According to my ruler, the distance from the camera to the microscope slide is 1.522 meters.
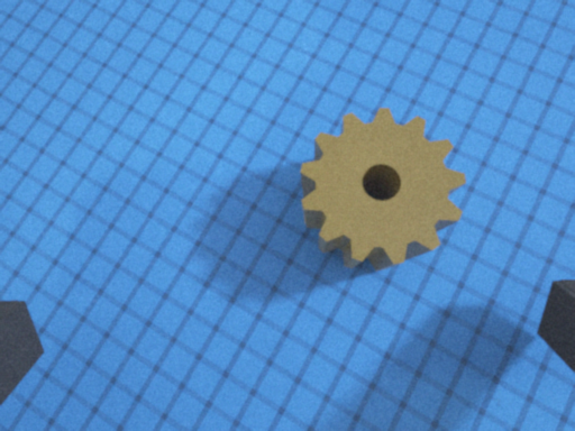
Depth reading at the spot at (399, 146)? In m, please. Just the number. 0.076
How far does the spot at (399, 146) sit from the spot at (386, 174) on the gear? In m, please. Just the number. 0.007
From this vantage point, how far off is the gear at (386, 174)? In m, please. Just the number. 0.08
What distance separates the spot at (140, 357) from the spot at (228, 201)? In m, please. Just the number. 0.046
